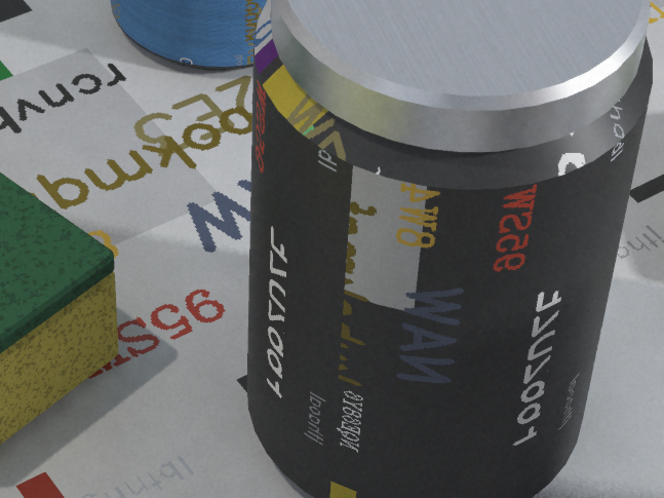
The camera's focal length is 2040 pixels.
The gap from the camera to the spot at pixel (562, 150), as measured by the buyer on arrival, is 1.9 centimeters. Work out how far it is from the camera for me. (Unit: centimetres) That 1.9 centimeters doesn't fit this picture. I'd estimate 41.2 centimeters.
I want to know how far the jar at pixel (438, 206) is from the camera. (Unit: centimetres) Around 41.1 centimeters.
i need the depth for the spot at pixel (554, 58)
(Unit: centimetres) That's 40.6 centimeters.
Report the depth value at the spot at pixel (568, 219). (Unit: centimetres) Approximately 42.3 centimeters.
